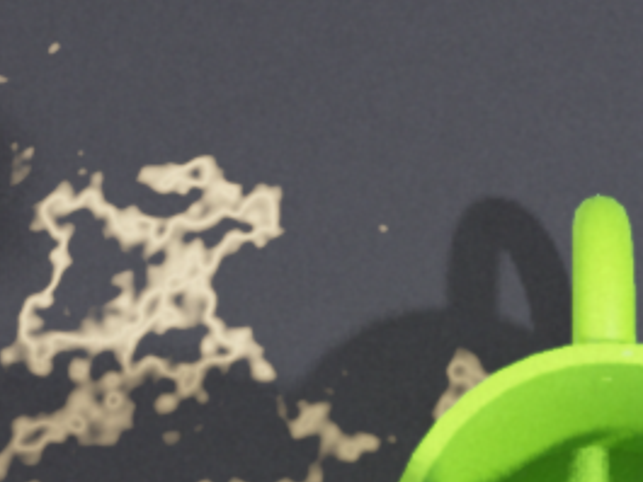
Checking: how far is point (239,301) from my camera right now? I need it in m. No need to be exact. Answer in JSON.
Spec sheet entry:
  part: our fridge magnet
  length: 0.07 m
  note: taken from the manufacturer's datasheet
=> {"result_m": 0.25}
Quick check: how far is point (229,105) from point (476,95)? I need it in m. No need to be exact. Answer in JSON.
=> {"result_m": 0.06}
